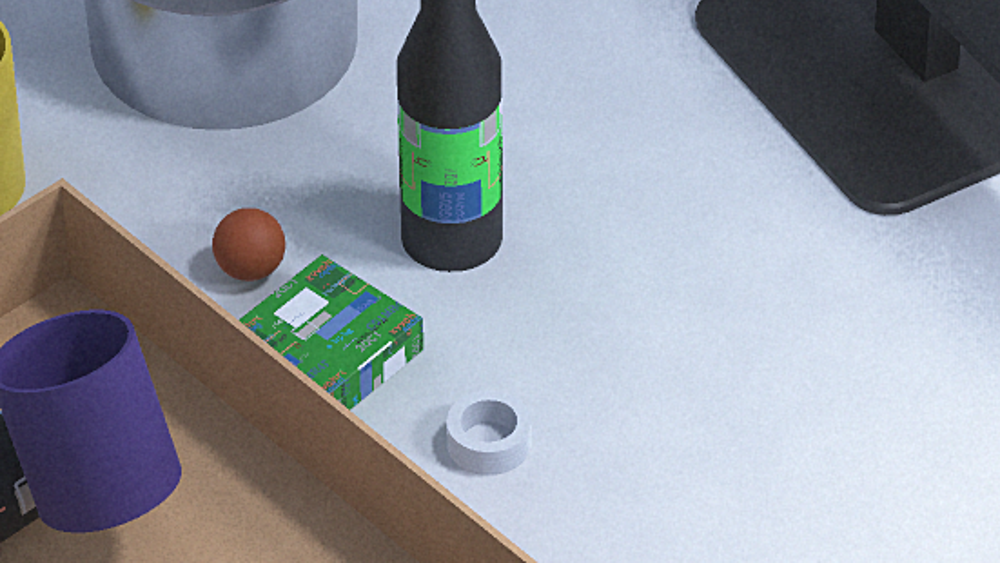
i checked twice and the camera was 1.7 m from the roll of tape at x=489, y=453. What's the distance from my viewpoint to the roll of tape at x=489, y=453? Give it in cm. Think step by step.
Depth = 170.0 cm (from the question)
There's nothing to calculate: the depth is 170.0 cm.
